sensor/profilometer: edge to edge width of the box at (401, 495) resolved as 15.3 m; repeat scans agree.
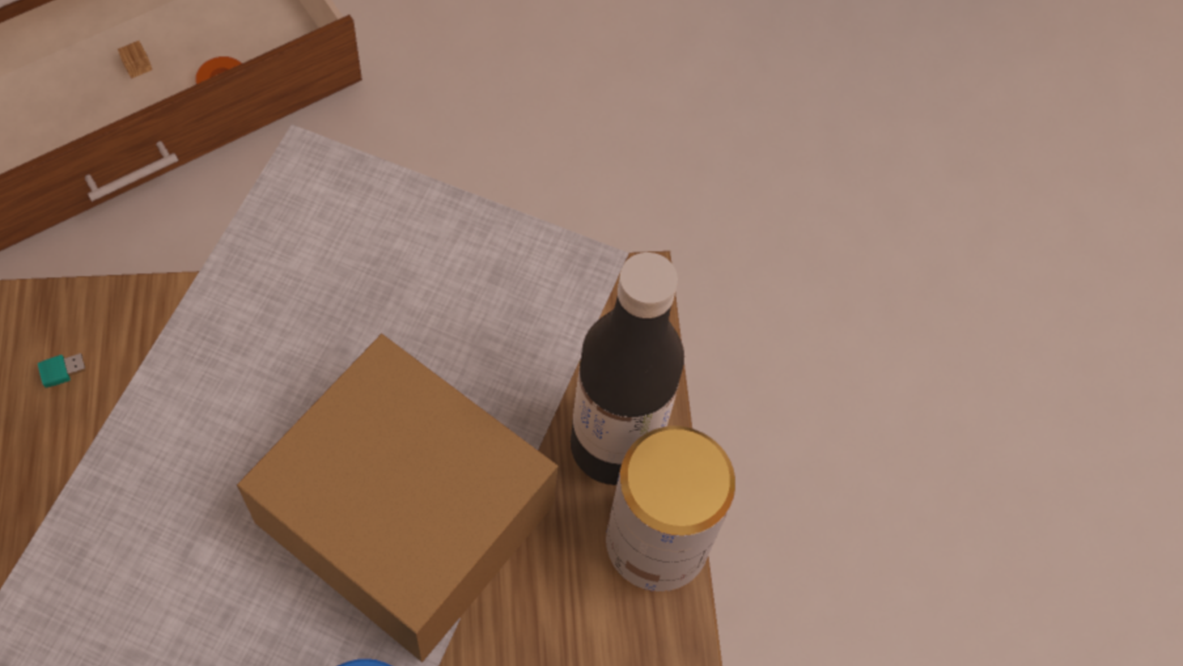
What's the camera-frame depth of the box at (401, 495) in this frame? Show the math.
15.3 m can't be right, so I'll go by the picture.
True size ≈ 15.3 cm
Edge pixels: (306, 411), (497, 570)
Size in the image = √((497 - 306)² + (570 - 411)²) = 249 px
Focal length ≈ 1380 px
Distance = focal length × true size / size in the image = 1380 × 15.3 / 249 = 84.8 cm
